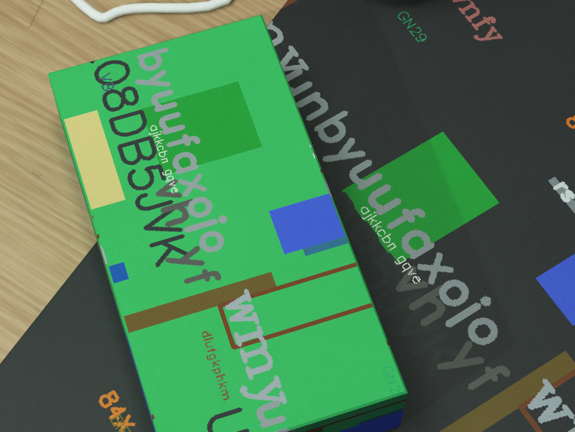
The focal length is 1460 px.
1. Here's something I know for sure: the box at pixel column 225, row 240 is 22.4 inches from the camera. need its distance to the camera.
22.4 inches
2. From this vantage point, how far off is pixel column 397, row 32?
26 inches
